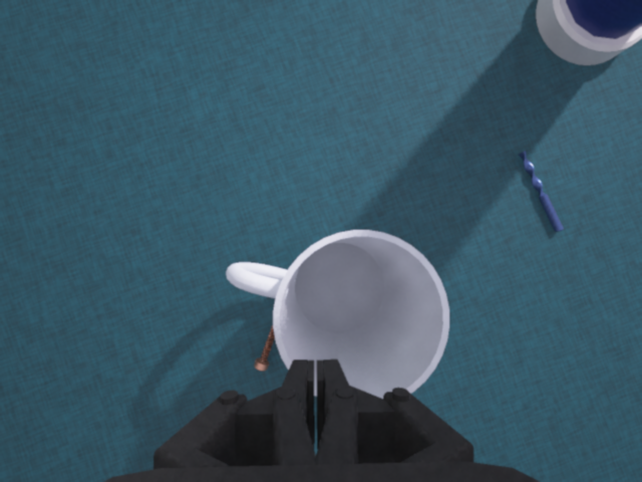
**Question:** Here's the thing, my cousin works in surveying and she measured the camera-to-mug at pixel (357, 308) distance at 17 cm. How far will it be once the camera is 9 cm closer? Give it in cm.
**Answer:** 8 cm

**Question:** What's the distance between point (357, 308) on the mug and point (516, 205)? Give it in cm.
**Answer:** 12.2 cm

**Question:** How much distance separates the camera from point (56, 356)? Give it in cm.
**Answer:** 16.7 cm

